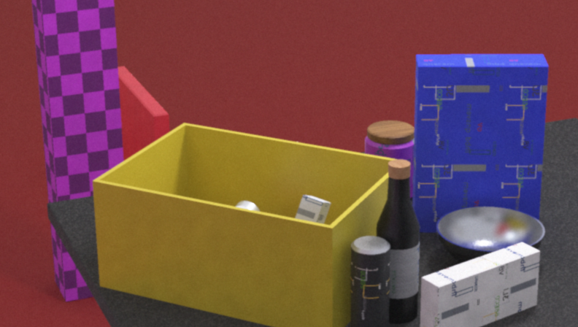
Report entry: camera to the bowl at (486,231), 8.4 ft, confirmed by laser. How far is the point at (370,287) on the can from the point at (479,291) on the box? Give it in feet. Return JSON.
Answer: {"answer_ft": 0.6}
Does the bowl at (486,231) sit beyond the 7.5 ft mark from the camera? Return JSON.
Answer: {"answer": true}
